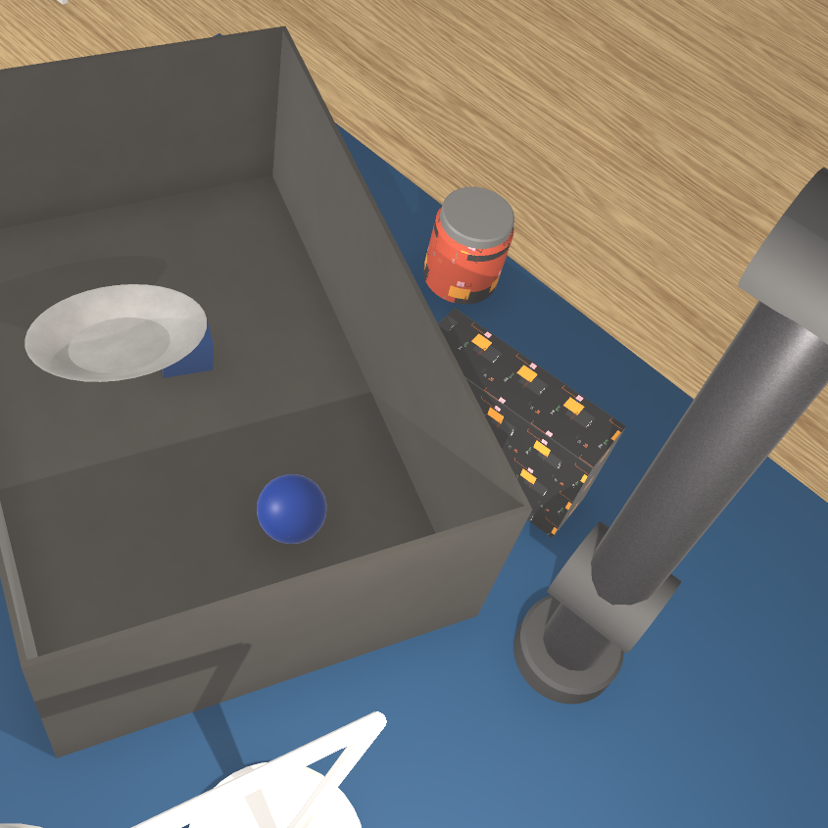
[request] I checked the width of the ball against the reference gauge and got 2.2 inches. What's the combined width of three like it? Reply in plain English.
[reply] That would be 6.6 inches.
